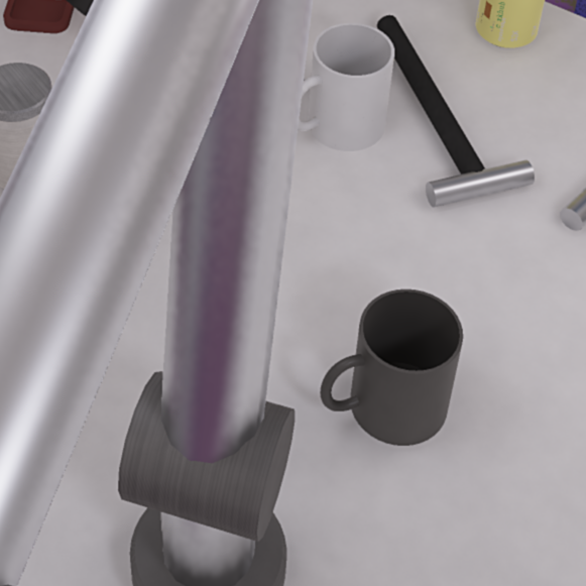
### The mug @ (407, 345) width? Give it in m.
0.1 meters.

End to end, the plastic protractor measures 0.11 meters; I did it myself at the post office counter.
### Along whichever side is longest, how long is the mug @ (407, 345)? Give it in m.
0.14 meters.

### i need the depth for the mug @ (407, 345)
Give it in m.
1.26 meters.

